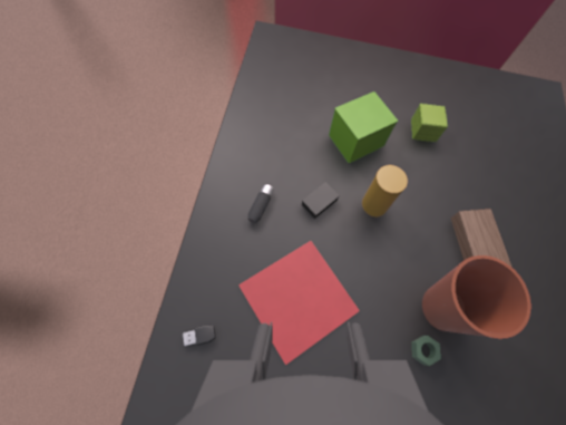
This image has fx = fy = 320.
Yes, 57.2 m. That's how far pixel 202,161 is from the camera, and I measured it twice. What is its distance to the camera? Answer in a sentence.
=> 57.2 m can't be right. It looks like about 57.2 inches.
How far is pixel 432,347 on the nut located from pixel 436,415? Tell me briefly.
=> 2.6 inches or so.
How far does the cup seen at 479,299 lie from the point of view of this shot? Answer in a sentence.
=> Its depth is about 13.1 inches.
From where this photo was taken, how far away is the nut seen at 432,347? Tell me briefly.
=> Around 13.2 inches.
